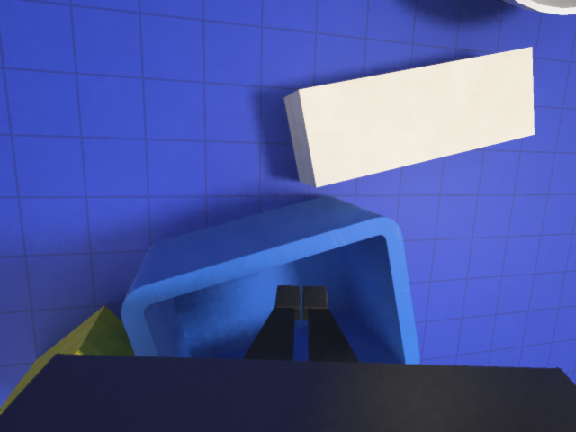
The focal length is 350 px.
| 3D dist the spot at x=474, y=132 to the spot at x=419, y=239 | 73 mm. |
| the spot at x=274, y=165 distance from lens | 195 mm. |
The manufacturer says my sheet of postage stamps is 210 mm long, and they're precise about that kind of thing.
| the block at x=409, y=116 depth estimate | 177 mm. |
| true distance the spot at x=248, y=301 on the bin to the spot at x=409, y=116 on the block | 132 mm. |
